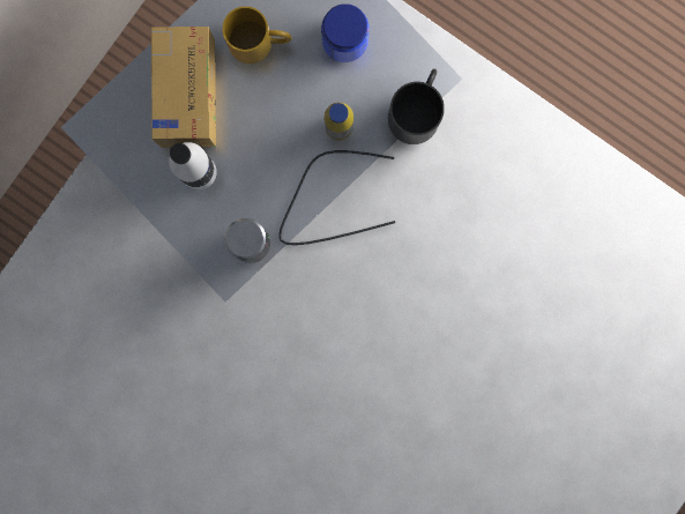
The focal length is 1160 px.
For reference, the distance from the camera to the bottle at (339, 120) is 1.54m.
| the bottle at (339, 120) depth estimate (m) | 1.54 |
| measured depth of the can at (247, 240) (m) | 1.54 |
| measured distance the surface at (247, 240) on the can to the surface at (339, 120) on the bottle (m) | 0.2 |
